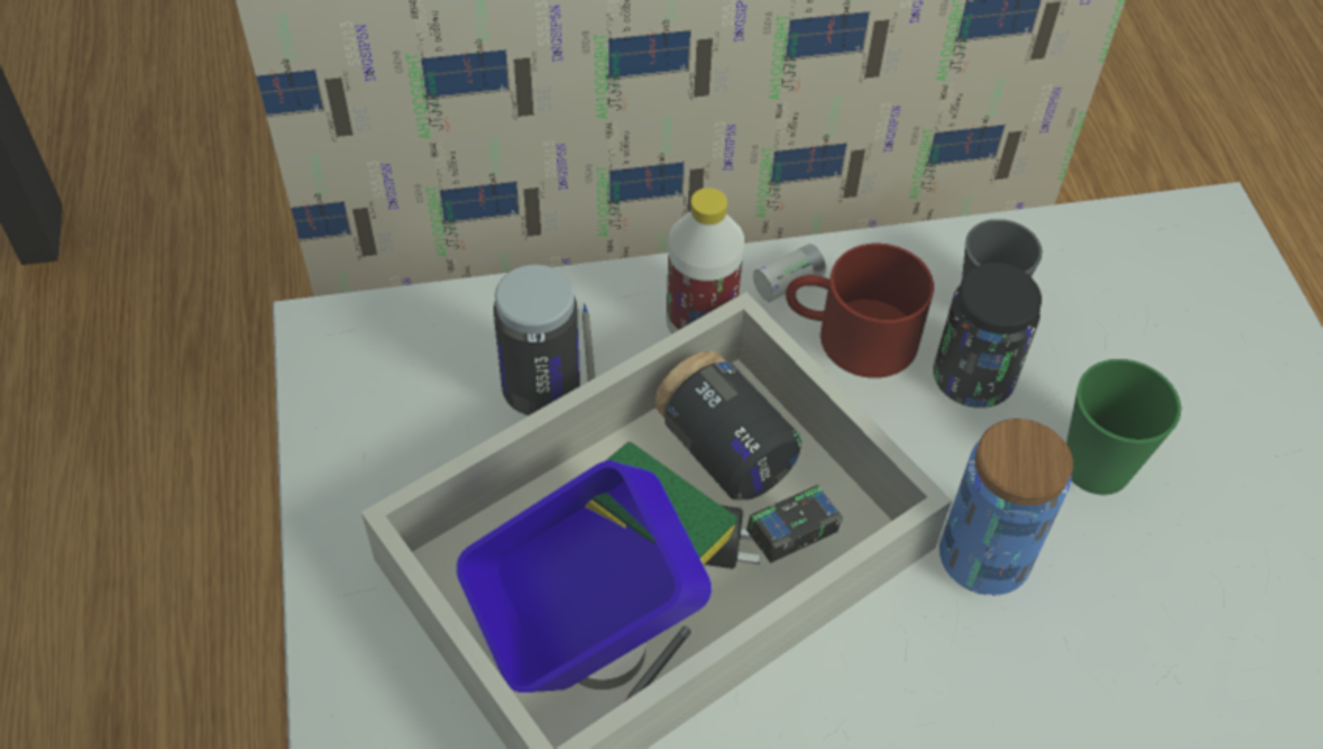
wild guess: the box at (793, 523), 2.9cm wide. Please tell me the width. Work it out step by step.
Distance from the camera ≈ 116.2 cm
Edge pixels: (783, 500), (805, 547)
Size in the image = √((805 − 783)² + (547 − 500)²) = 52 px
Focal length ≈ 1470 px
Real size = distance from the camera × size in the image / focal length = 116.2 × 52 / 1470 = 4.1 cm
